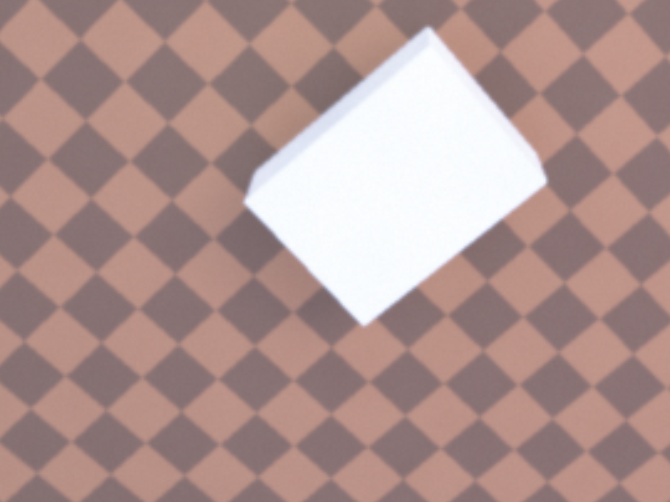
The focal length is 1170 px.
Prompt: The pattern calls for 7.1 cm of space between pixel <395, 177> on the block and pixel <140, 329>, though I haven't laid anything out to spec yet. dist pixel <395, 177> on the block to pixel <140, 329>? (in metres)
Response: 0.092 m

